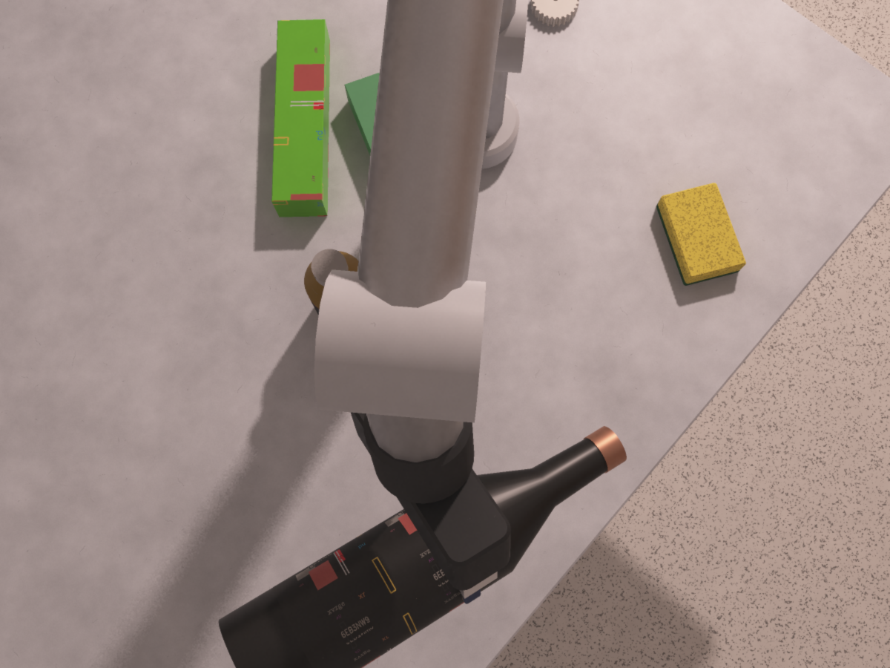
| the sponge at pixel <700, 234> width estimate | 6 centimeters |
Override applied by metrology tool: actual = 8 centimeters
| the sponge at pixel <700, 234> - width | 8 centimeters |
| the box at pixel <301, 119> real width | 7 centimeters |
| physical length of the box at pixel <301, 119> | 26 centimeters |
